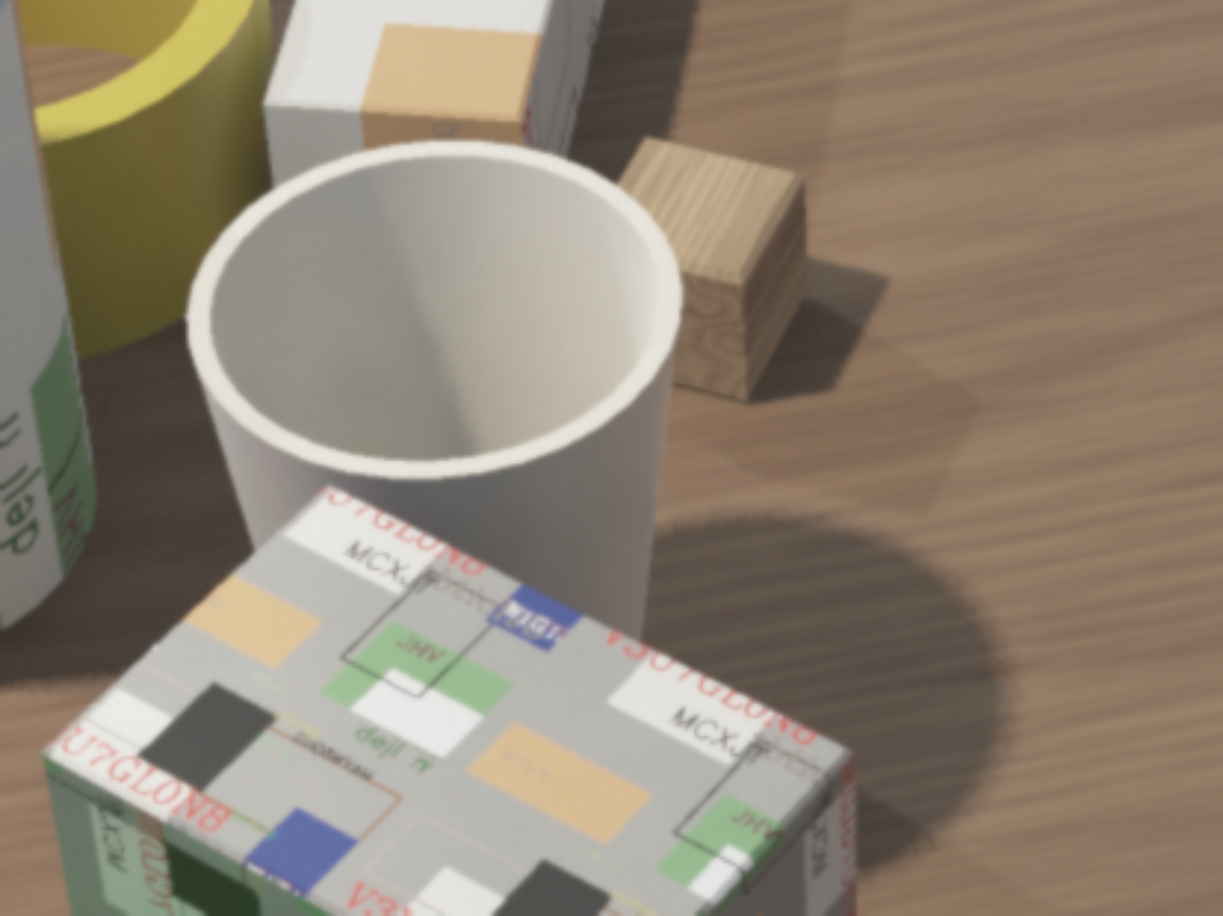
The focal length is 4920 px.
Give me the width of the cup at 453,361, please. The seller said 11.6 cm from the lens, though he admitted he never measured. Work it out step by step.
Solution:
Depth ~ 70.4 cm
Opposite edges: (193, 348), (666, 405)
Size in the image = sqrt((666 - 193)**2 + (405 - 348)**2) = 476 px
Physical size = depth * size in the image / focal length = 70.4 * 476 / 4920 = 6.8 cm
